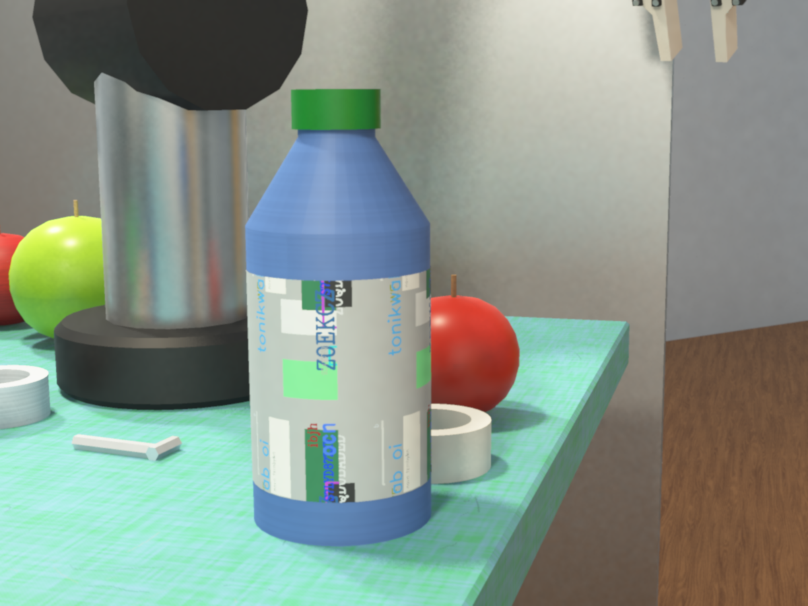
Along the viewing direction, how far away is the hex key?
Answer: Roughly 0.489 metres from the viewpoint.
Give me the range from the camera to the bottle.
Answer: Around 0.377 metres.
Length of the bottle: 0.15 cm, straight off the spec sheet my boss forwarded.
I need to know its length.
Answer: It looks closer to 0.149 metres, so I'd double-check that 0.15 cm.
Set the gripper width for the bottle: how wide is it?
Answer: Just about 0.061 metres.
